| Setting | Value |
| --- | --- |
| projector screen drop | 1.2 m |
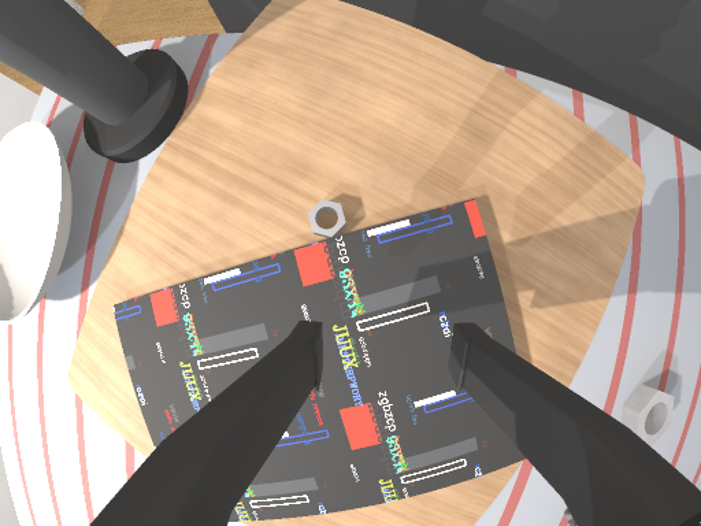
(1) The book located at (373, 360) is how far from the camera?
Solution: 0.186 m
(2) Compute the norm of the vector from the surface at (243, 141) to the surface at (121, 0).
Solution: 1.677 m
